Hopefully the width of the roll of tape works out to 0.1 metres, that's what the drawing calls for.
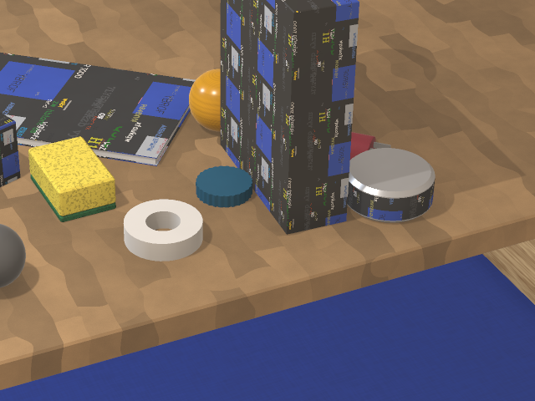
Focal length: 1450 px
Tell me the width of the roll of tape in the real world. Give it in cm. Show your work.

Depth ≈ 130.5 cm
Edge pixels: (124, 230), (202, 230)
Size in pixels = 202 - 124 = 78 px
Physical size = depth · size in pixels / focal length = 130.5 · 78 / 1450 = 7.0 cm
